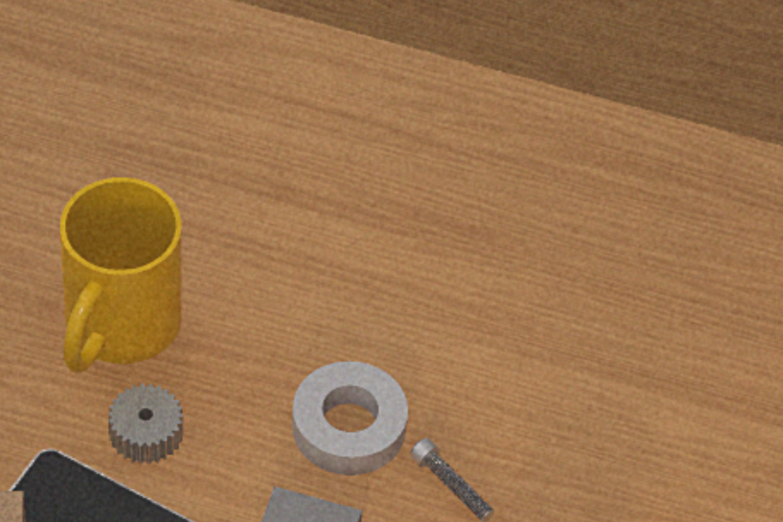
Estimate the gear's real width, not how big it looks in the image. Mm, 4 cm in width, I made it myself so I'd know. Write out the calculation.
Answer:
Physical size ≈ 4.0 cm (your figure)
So the width is 4.0 cm.
